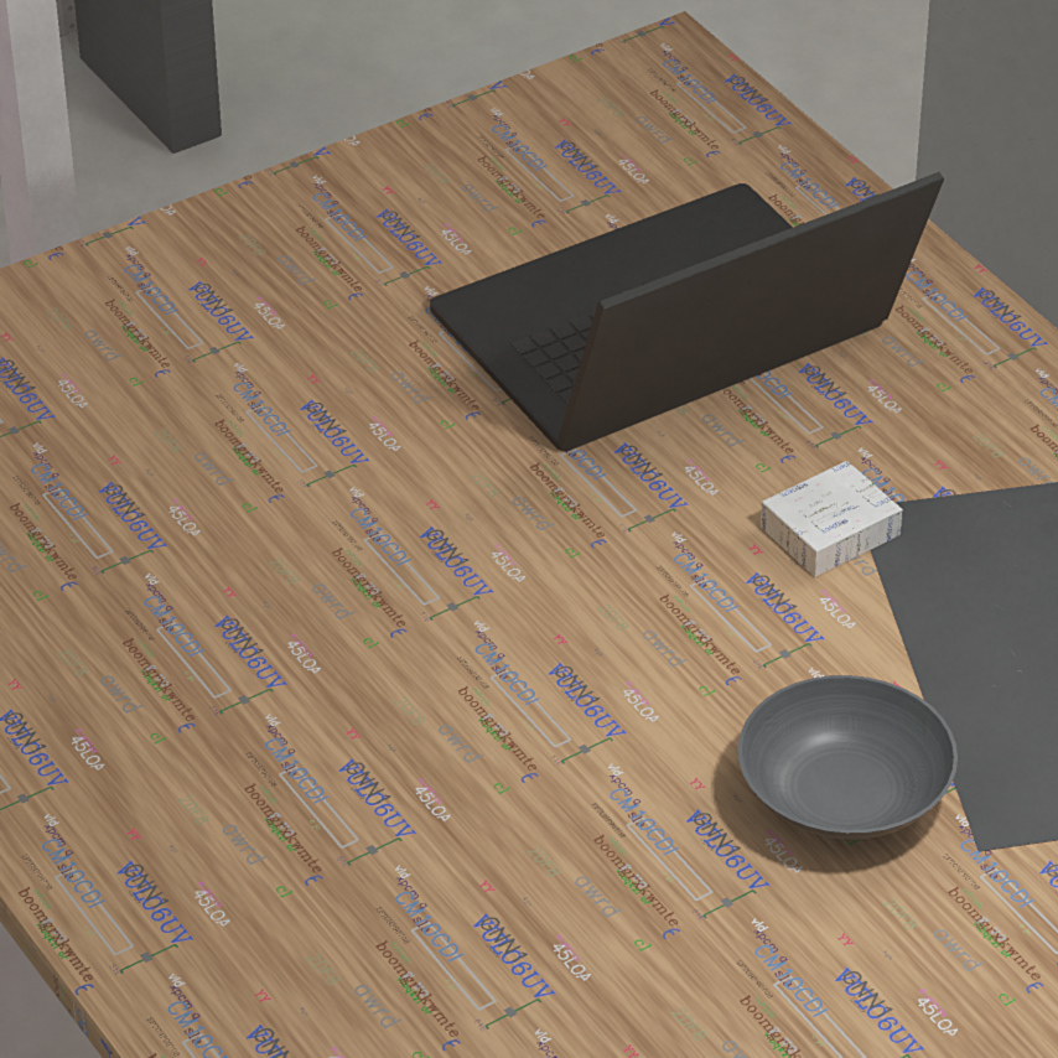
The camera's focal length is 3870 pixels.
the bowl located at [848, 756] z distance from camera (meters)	2.91
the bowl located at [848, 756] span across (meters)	0.16
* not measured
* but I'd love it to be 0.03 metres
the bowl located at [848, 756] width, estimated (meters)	0.16
